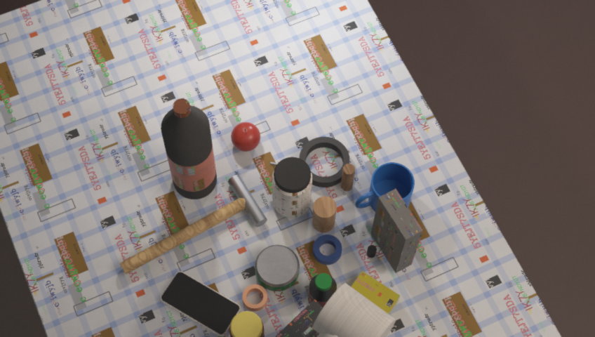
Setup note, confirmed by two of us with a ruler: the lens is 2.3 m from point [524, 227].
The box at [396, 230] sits 1.4 m from the camera.
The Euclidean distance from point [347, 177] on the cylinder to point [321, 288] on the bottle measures 0.2 m.
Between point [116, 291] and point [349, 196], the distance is 0.4 m.
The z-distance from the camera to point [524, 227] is 2.3 m.
